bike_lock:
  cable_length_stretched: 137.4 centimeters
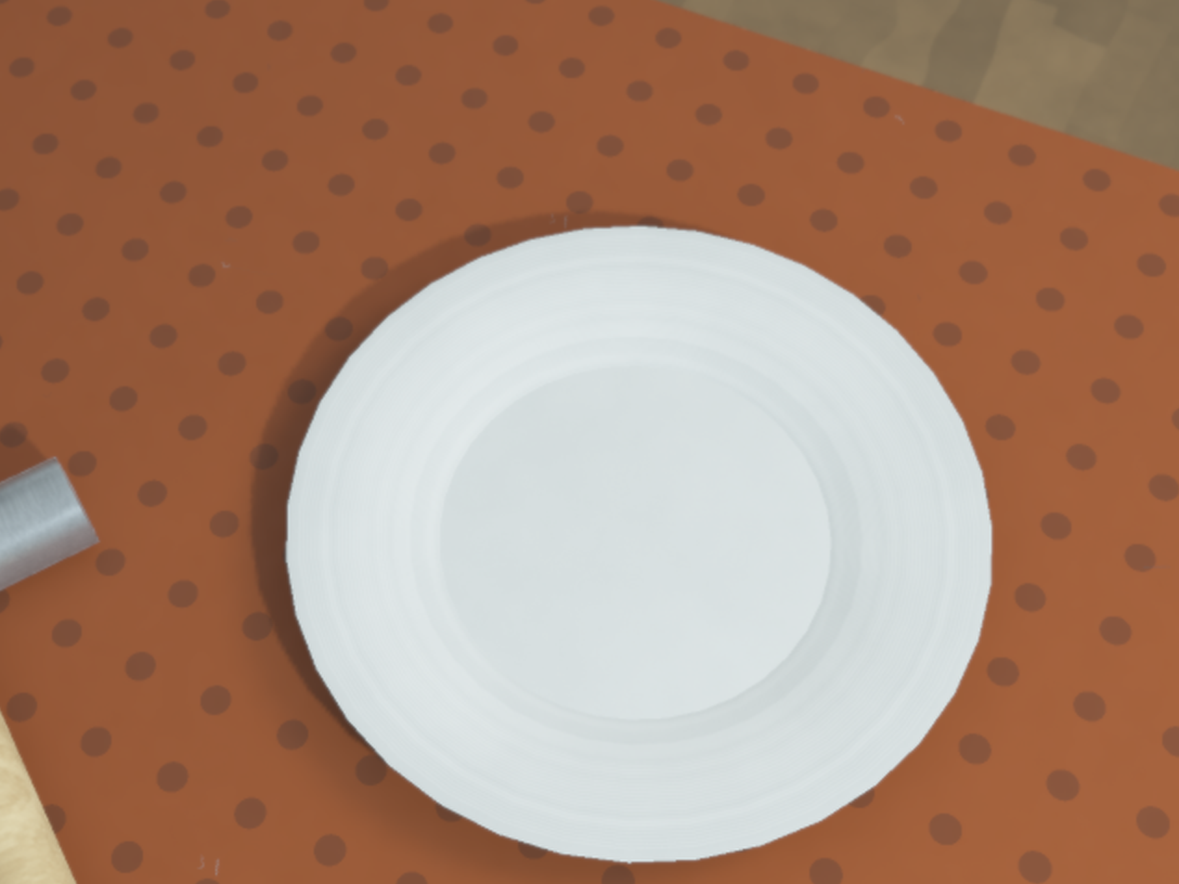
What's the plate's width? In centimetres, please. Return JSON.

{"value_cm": 19.1}

